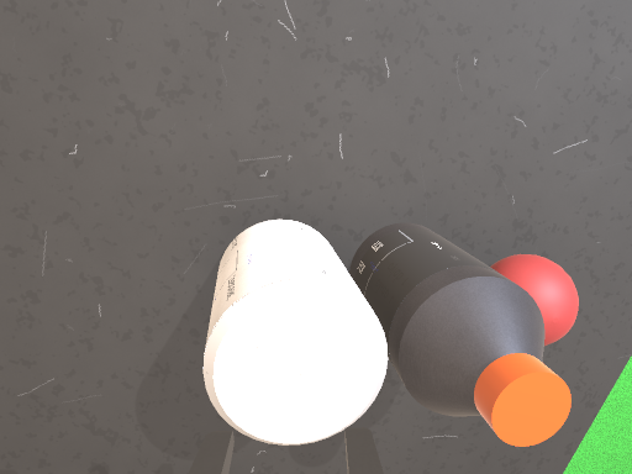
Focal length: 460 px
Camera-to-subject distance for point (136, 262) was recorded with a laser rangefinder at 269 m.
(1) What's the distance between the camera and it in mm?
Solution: That 269 m doesn't fit this picture. I'd estimate 269mm.
